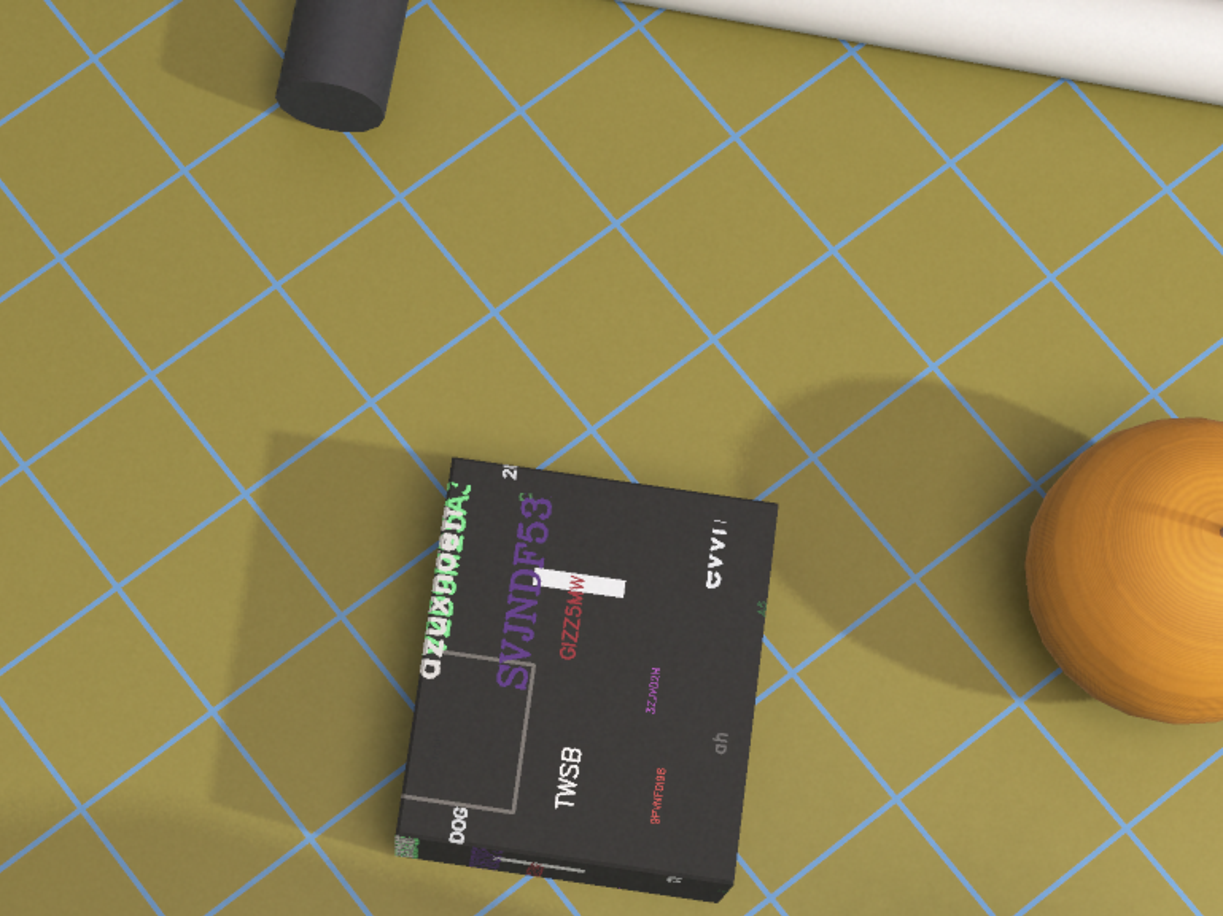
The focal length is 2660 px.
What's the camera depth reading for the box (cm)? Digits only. 59
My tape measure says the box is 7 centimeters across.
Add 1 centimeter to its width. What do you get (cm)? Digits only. 8
